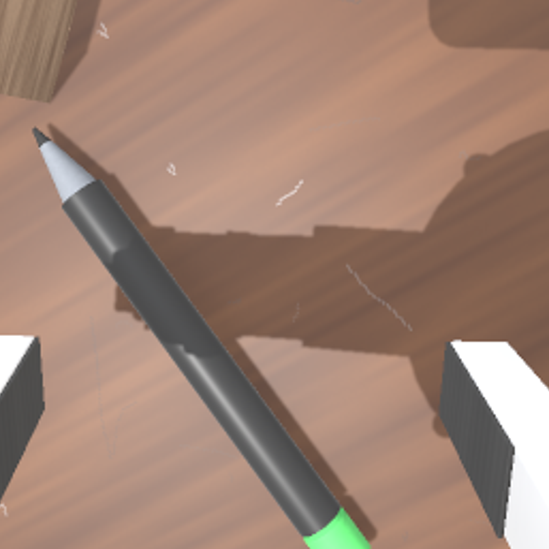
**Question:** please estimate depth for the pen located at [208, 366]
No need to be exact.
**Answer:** Seen from the camera, the pen located at [208, 366] lies at a depth of 0.14 m.

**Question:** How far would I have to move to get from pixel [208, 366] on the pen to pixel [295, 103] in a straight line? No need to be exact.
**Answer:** Straight-line distance, pixel [208, 366] on the pen to pixel [295, 103]: 0.05 m.

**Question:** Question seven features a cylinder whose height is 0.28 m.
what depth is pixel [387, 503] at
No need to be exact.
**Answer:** Pixel [387, 503] sits 0.15 m from the camera.

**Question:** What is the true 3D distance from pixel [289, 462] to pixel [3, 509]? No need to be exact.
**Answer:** The Euclidean distance from pixel [289, 462] to pixel [3, 509] measures 0.07 m.

